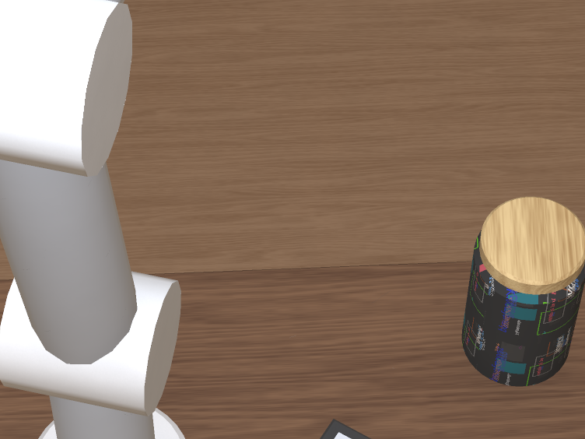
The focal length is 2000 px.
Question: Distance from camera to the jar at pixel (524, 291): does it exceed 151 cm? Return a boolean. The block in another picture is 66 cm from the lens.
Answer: false

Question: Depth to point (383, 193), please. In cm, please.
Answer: 248

